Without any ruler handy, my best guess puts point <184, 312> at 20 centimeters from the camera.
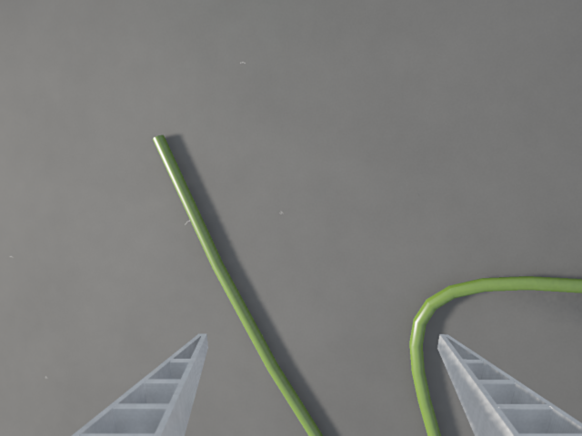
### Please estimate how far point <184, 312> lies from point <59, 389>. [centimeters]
roughly 10.3 centimeters

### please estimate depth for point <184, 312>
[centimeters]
roughly 21.6 centimeters

